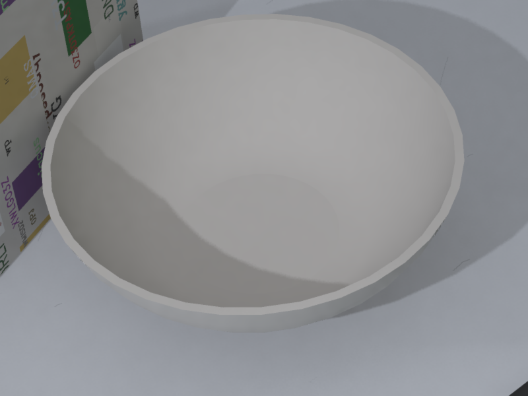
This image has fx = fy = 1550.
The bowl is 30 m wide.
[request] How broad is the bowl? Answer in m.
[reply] That 30 m doesn't fit this picture. I'd estimate 0.14 m.
